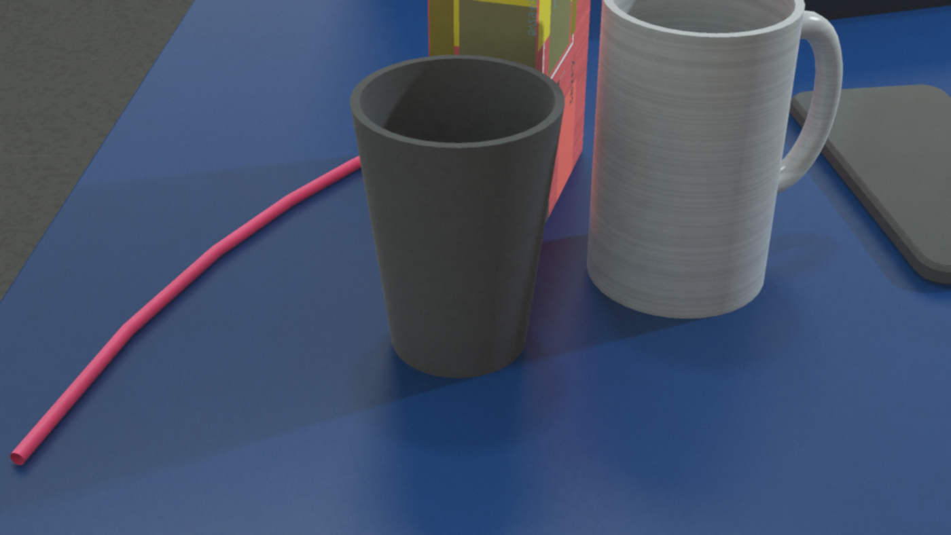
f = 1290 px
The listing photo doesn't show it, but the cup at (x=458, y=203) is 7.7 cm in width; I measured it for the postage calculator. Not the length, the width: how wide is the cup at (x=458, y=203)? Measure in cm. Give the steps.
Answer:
Real size ~ 7.7 cm, as given
So the width is 7.7 cm.
